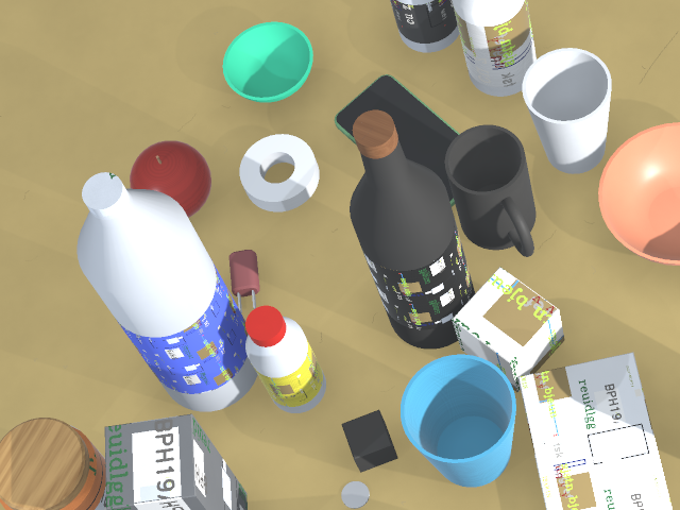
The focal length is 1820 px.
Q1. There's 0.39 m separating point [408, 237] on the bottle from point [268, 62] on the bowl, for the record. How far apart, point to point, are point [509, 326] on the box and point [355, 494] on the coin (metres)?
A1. About 0.19 m

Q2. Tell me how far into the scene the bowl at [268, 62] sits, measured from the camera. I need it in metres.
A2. About 1.7 m

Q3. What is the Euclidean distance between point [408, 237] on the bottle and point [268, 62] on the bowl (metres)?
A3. 0.39 m

